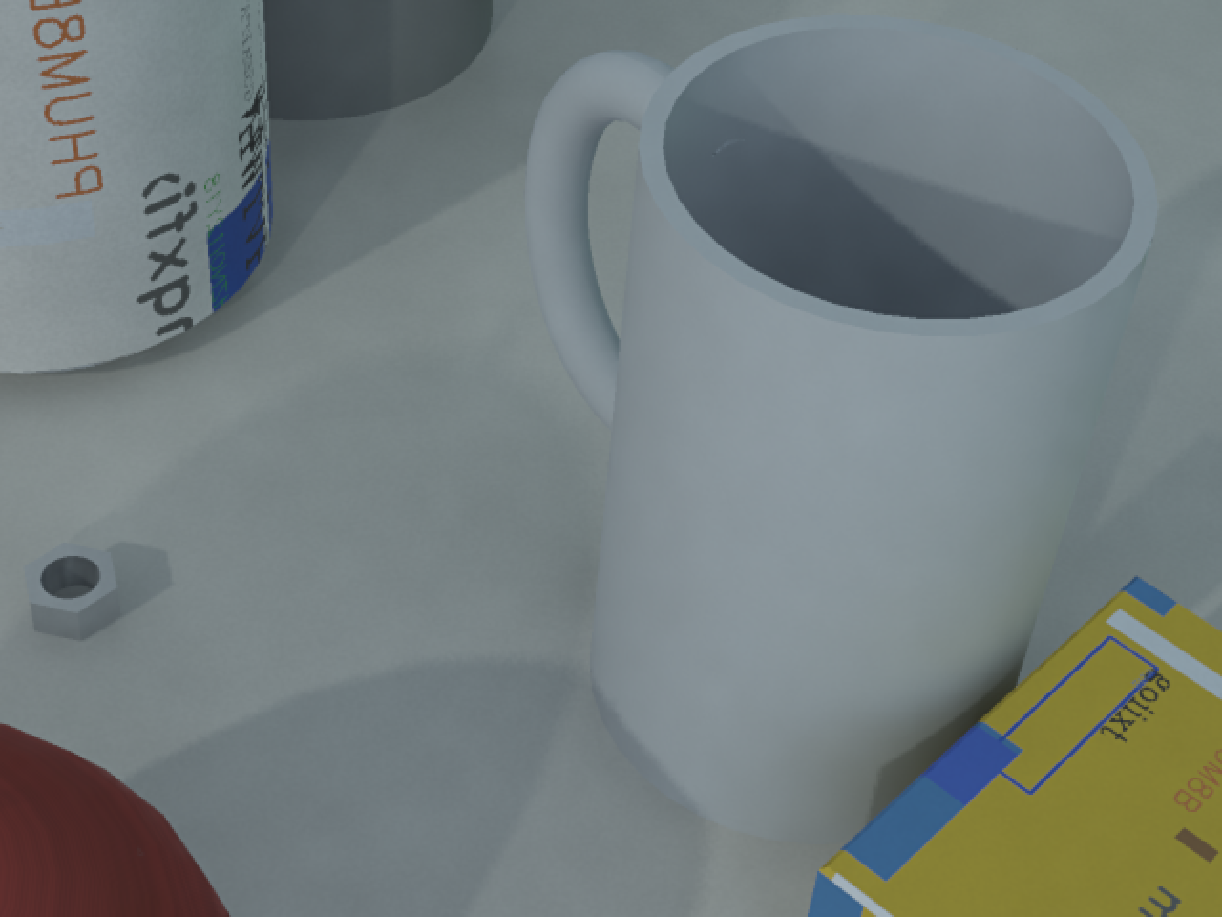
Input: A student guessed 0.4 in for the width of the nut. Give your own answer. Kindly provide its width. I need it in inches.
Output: About 0.5 in across.
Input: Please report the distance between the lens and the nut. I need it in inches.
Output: 13.5 in from the camera.
